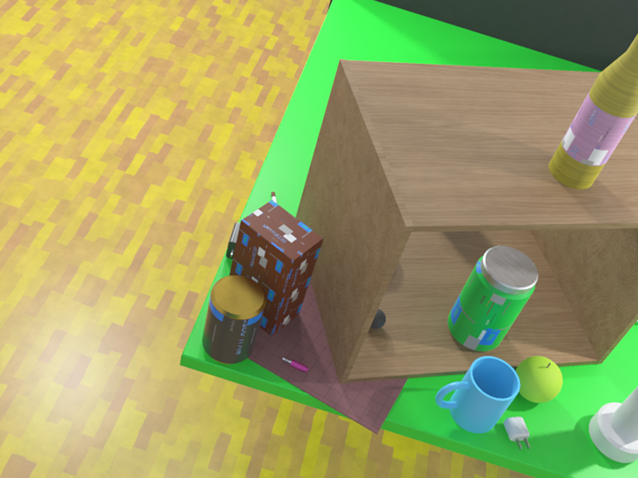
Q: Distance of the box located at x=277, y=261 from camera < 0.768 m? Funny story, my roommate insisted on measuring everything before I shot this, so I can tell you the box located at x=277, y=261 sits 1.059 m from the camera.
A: nope
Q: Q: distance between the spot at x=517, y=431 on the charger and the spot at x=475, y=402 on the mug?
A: about 0.088 m
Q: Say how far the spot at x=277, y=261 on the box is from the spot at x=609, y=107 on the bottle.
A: about 0.449 m
